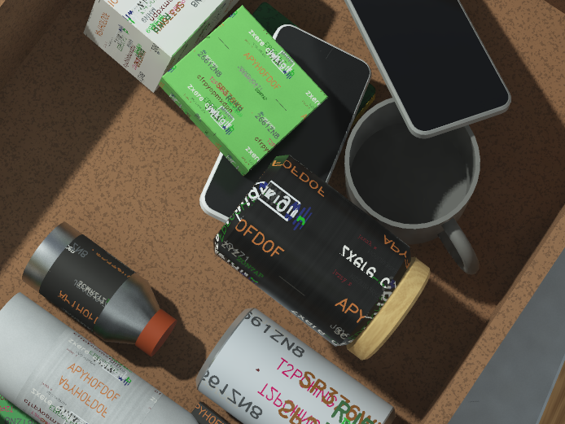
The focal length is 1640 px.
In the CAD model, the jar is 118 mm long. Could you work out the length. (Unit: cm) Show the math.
True span = 11.8 cm, as given
So the length is 11.8 cm.
